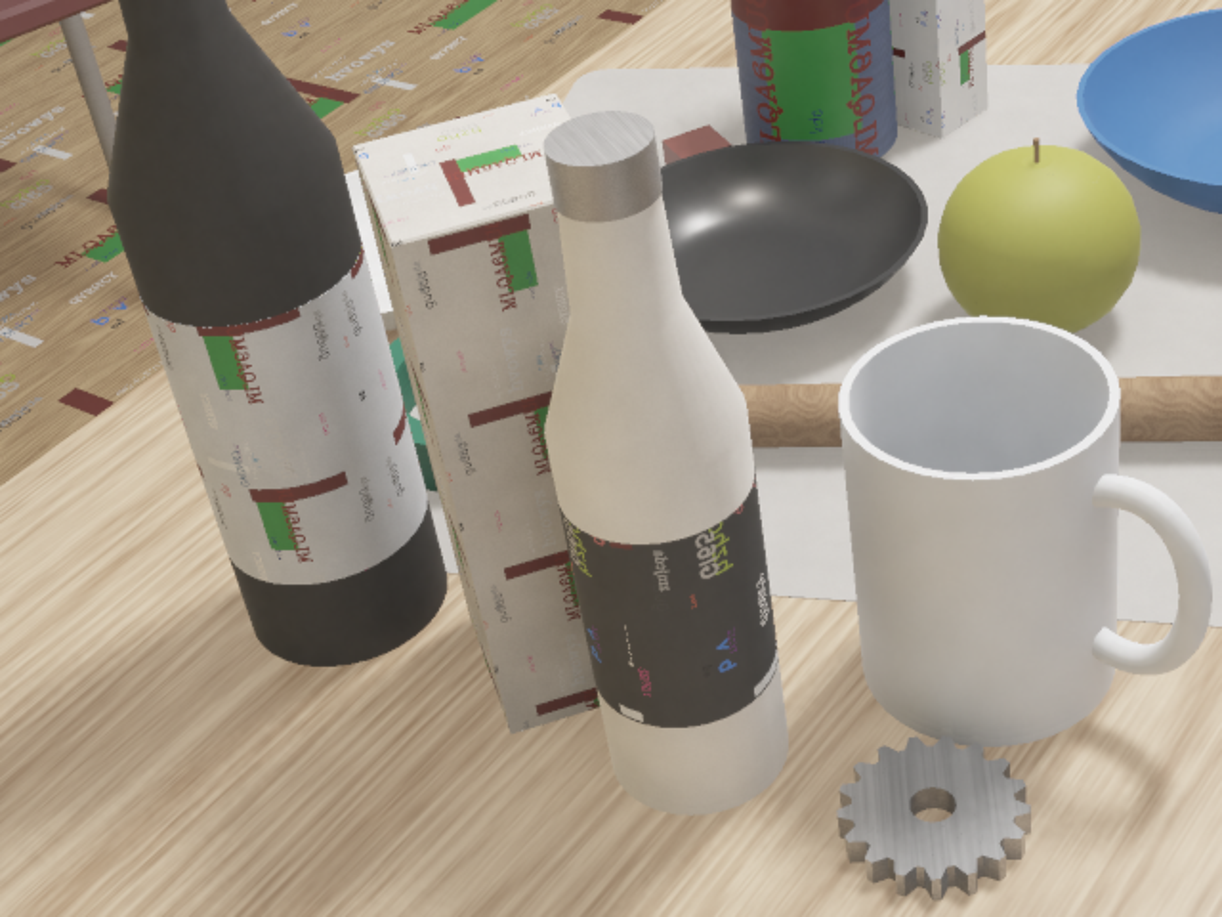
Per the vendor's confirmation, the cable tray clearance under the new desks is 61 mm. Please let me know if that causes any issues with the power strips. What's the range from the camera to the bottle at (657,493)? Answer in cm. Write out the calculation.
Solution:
True span ≈ 5.8 cm
Opposite edges: (554, 482), (750, 443)
Apparent span = √((750 - 554)² + (482 - 443)²) = 200 px
Focal length ≈ 1970 px
Depth = focal length · true span / apparent span = 1970 · 5.8 / 200 = 57.1 cm
